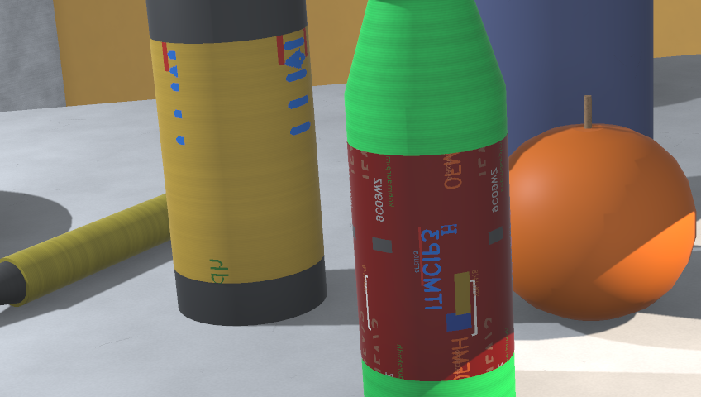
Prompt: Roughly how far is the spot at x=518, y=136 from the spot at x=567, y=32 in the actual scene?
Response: approx. 4.1 cm

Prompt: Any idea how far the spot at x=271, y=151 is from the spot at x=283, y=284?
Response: approx. 4.5 cm

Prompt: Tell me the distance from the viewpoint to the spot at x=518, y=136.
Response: approx. 47.5 cm

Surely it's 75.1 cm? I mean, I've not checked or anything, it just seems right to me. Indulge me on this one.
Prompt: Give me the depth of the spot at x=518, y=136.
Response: approx. 47.5 cm

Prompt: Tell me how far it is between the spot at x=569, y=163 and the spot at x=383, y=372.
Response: approx. 9.1 cm

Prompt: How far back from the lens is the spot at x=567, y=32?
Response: approx. 46.3 cm

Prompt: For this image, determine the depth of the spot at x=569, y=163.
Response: approx. 39.6 cm

